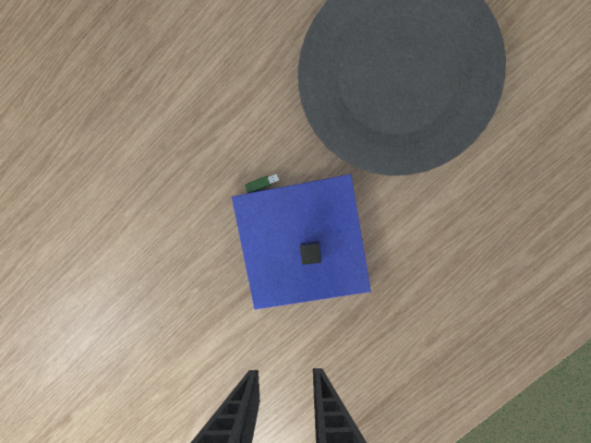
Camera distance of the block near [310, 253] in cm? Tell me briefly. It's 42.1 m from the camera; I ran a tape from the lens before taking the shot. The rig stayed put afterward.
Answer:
42.1 m can't be right. It looks like about 42.1 centimetres.
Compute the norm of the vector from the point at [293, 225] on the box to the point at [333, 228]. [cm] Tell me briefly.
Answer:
Approximately 4.8 centimetres.
